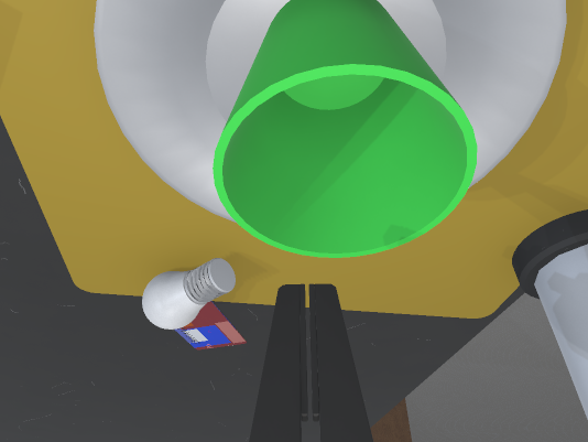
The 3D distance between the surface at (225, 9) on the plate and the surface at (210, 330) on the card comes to 30 centimetres.
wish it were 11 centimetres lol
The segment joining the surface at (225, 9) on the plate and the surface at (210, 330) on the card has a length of 30 centimetres.
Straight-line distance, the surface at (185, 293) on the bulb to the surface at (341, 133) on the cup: 16.5 centimetres.
